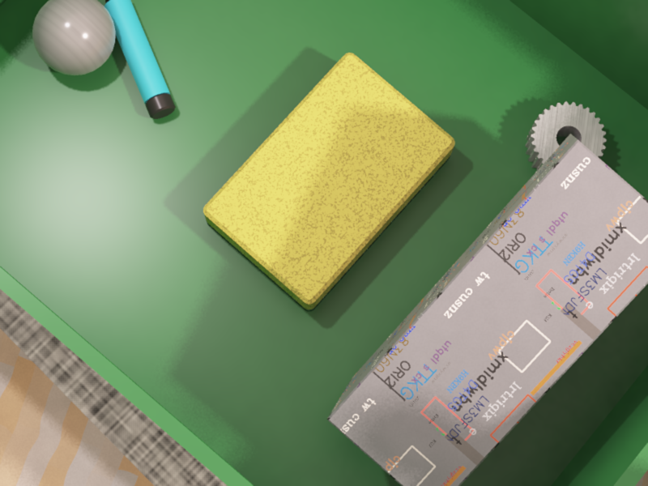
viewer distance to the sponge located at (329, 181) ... 73 centimetres.
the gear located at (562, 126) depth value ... 74.6 centimetres.
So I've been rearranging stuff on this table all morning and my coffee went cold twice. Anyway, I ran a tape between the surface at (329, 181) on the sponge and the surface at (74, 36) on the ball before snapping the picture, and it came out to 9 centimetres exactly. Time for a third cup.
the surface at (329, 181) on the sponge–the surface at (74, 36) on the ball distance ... 9 centimetres.
